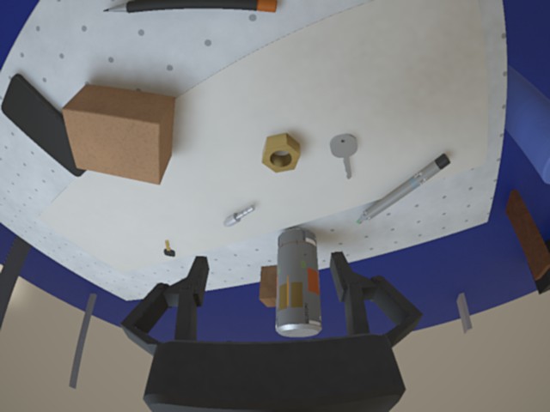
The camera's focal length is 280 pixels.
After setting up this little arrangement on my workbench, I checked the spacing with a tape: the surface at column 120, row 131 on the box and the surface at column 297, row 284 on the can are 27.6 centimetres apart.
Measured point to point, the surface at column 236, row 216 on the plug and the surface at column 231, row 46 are 23 centimetres apart.
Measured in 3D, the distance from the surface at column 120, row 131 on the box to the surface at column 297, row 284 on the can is 27.6 centimetres.
